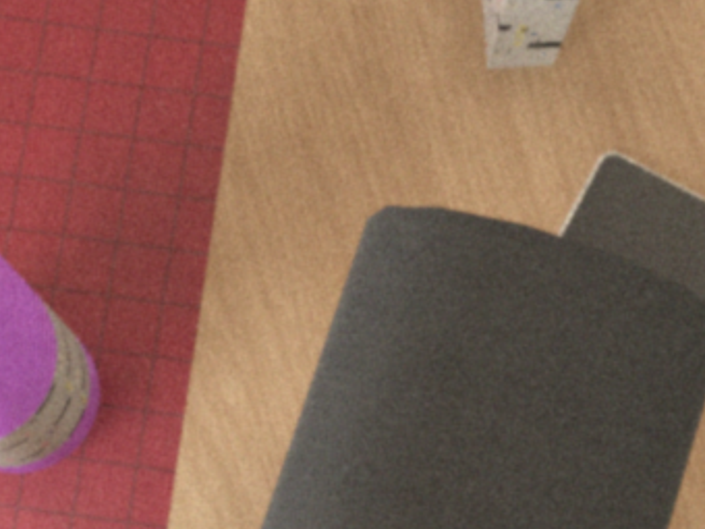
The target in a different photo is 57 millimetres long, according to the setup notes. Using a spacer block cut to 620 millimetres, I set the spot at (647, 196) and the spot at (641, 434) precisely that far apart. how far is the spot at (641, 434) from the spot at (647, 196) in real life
I get 620 millimetres.
